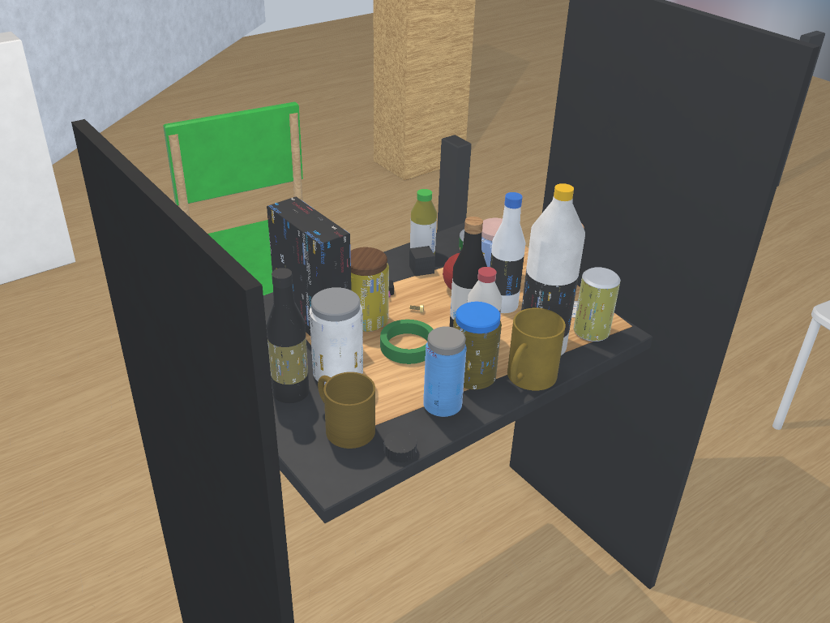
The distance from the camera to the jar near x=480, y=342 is 1.33 meters.
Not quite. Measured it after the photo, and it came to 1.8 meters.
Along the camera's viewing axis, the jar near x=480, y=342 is 1.8 meters out.
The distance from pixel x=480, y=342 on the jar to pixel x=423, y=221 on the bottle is 0.56 meters.
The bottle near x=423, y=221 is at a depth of 2.25 meters.
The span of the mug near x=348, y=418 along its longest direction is 0.16 meters.
